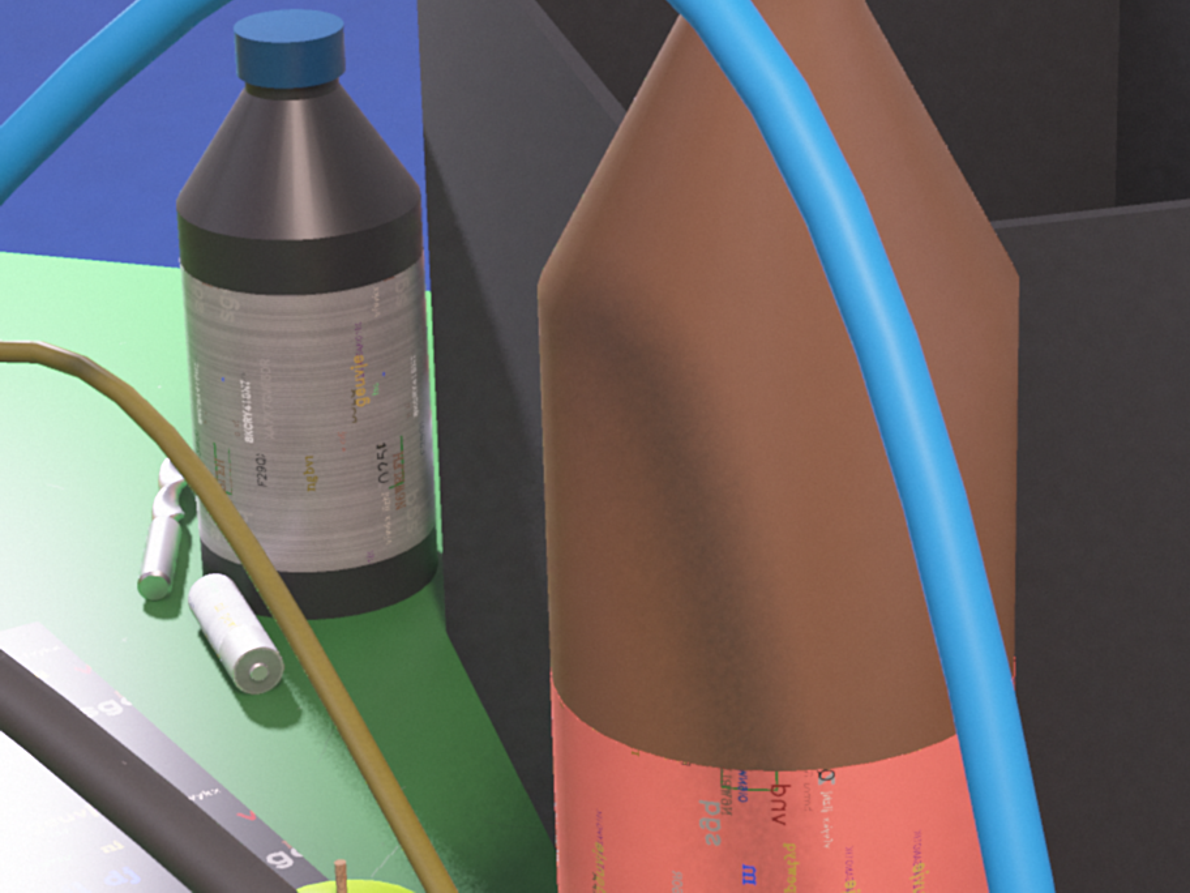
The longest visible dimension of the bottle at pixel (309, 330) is 17.1 cm.
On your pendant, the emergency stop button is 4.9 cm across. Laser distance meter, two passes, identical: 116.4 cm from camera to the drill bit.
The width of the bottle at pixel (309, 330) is 6.6 cm.
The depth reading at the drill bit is 116.4 cm.
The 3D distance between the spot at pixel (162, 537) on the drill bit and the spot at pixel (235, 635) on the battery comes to 7.8 cm.
